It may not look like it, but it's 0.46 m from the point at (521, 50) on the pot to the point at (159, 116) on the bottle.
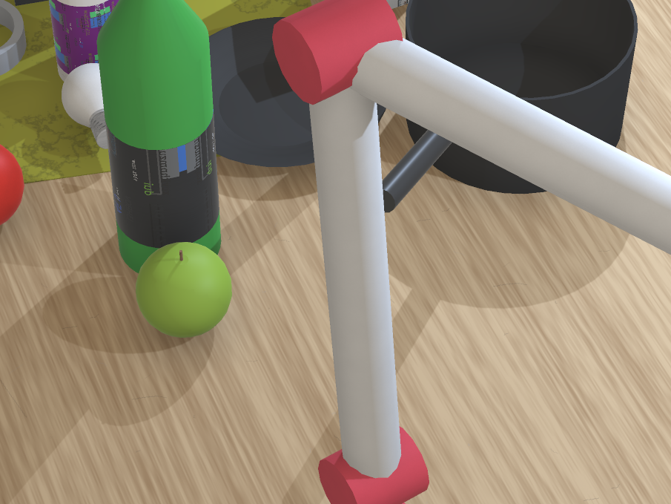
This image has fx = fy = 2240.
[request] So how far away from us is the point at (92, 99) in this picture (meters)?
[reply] 1.98
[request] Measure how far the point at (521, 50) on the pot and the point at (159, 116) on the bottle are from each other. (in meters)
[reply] 0.46
